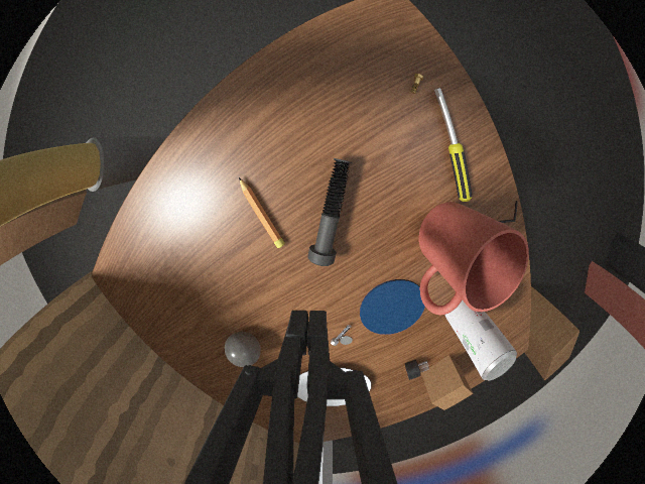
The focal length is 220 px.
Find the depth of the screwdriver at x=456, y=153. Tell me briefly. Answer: 20.2 cm or so.
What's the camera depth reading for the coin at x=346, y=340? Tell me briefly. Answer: It's about 31.7 cm away.
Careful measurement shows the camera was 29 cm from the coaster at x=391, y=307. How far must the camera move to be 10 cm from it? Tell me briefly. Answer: That would be 19 cm.
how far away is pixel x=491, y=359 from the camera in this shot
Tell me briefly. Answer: Depth: 17.4 cm.
